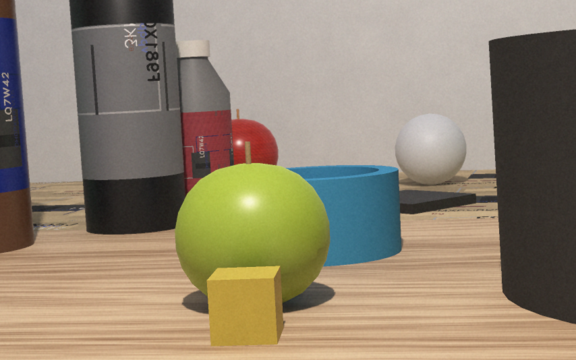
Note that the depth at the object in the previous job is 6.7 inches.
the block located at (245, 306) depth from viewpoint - 15.3 inches
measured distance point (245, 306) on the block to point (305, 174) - 10 inches
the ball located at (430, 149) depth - 36.7 inches
